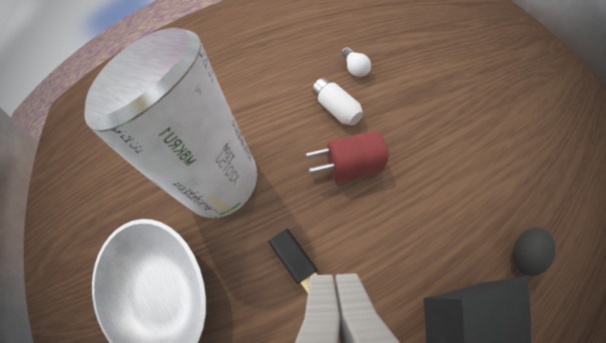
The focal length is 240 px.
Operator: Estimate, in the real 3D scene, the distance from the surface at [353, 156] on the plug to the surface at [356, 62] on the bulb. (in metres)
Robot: 0.113 m
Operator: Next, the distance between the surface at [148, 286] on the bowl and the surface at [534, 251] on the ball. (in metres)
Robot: 0.293 m
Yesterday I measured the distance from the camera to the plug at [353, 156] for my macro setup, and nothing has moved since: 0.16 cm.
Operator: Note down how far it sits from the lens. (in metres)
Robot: About 0.16 m, going by the photo. Is 0.16 cm a typo?
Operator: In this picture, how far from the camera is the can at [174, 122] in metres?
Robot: 0.086 m
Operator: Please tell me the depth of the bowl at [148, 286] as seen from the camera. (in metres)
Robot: 0.148 m
